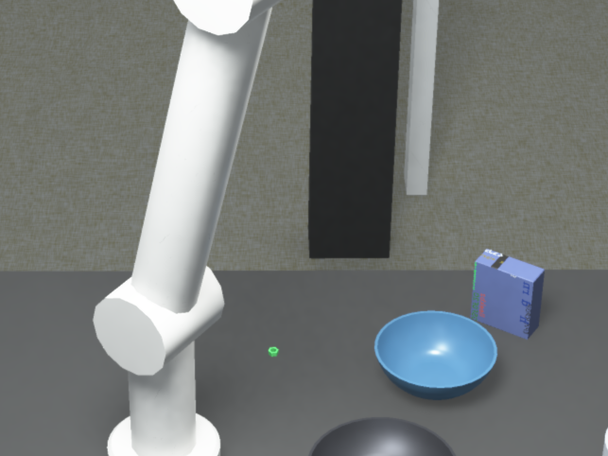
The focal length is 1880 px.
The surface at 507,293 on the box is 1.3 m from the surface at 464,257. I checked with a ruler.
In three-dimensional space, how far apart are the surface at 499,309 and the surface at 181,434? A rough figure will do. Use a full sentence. Measured point to point, the surface at 499,309 and the surface at 181,434 are 0.4 m apart.
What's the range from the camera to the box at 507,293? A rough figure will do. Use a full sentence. The range from the camera to the box at 507,293 is 1.8 m.
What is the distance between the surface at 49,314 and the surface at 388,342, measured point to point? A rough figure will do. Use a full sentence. The Euclidean distance from the surface at 49,314 to the surface at 388,342 measures 0.3 m.
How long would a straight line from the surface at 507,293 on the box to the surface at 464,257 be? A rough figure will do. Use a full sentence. The direct distance between the surface at 507,293 on the box and the surface at 464,257 works out to 1.3 m.
